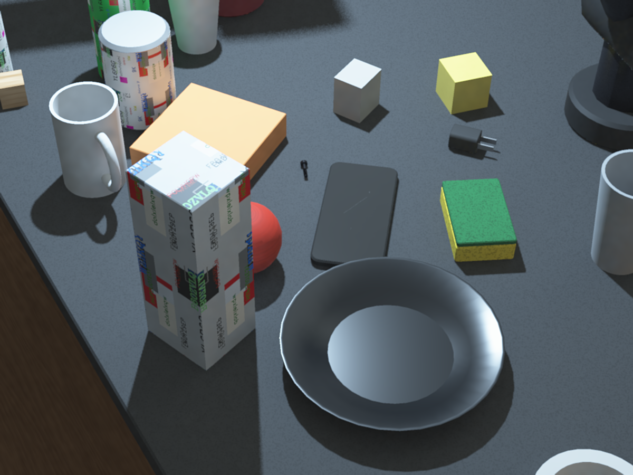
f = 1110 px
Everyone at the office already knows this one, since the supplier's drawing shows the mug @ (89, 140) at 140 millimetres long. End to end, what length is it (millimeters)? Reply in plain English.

The span of the mug @ (89, 140) along its longest direction is 140 millimetres.

